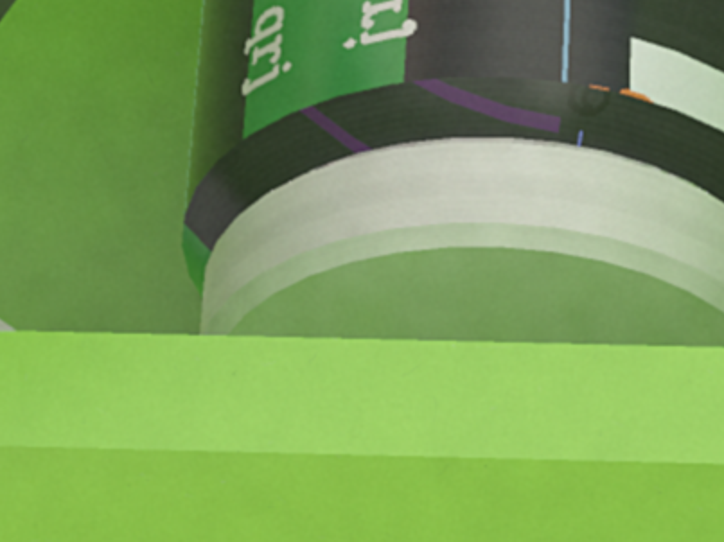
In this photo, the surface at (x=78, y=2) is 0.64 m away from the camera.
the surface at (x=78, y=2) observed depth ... 0.64 m
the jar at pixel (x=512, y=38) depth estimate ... 0.533 m
